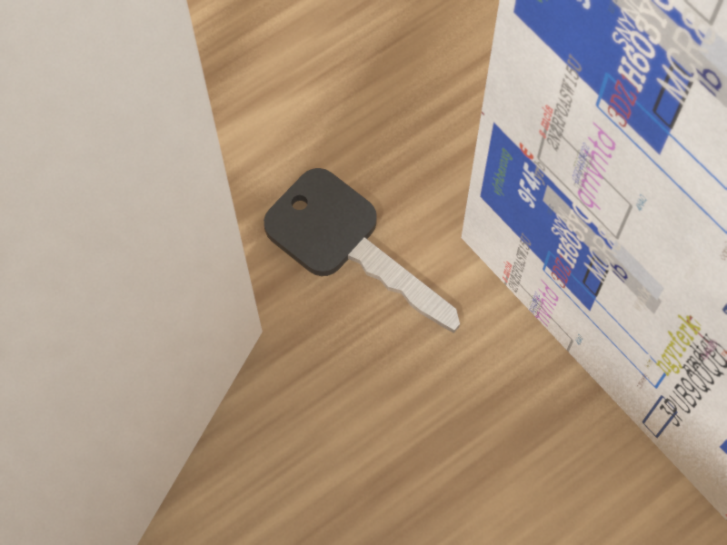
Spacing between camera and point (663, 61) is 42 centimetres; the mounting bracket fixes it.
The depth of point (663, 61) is 42 centimetres.
